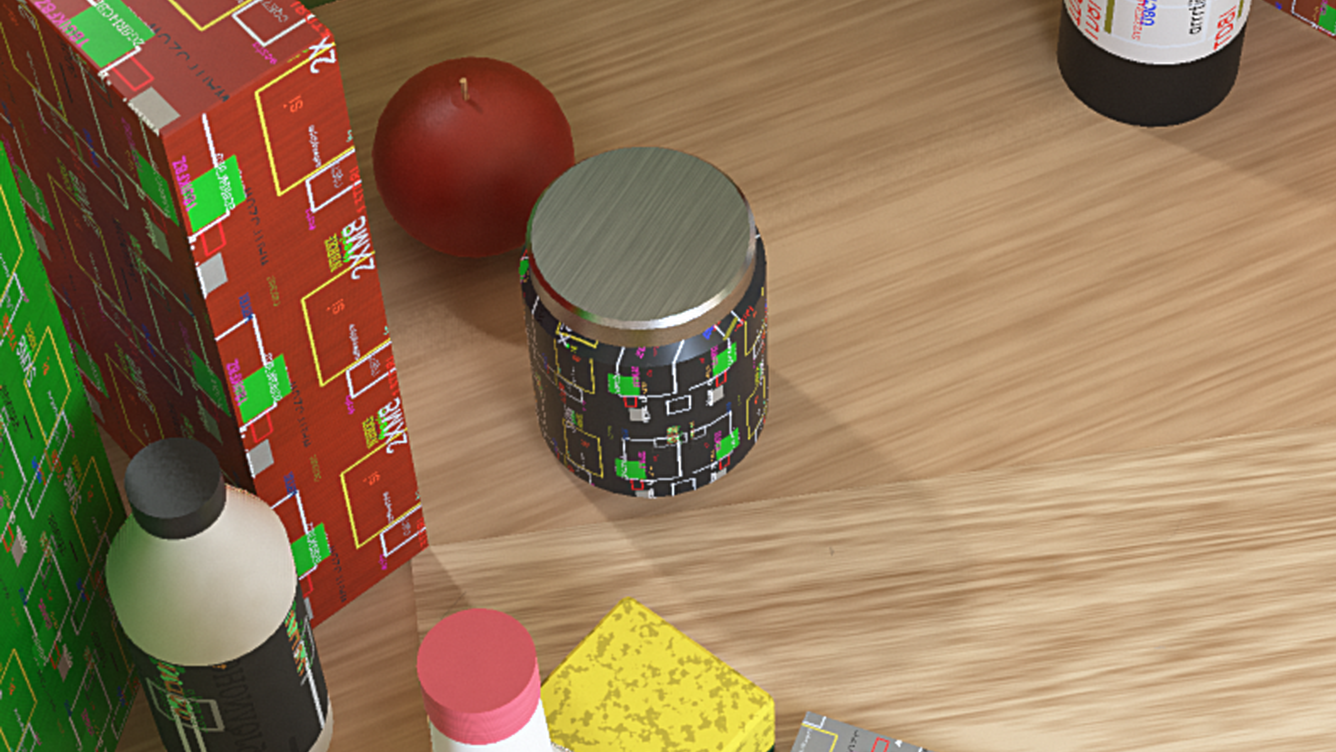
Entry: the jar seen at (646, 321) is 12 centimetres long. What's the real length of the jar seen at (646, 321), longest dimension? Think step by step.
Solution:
True size = 12.0 cm (as stated)
No estimate is needed, so the answer is 12.0 cm.
